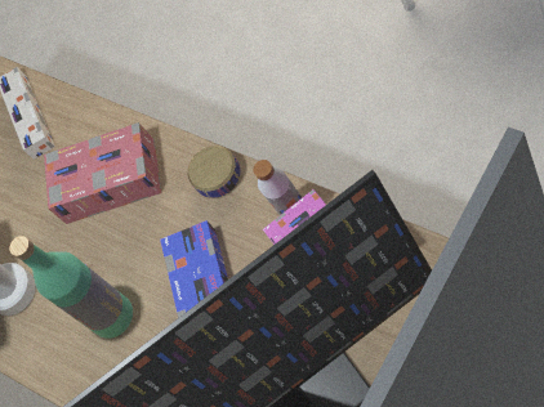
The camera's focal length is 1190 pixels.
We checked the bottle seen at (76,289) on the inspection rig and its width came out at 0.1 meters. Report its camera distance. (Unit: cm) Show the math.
True size = 10.0 cm (your figure)
Opposite edges: (55, 304), (84, 264)
Size in pixels = √((84 − 55)² + (304 − 264)²) = 49 px
Distance = focal length × true size / size in pixels = 1190 × 10.0 / 49 = 242.9 cm
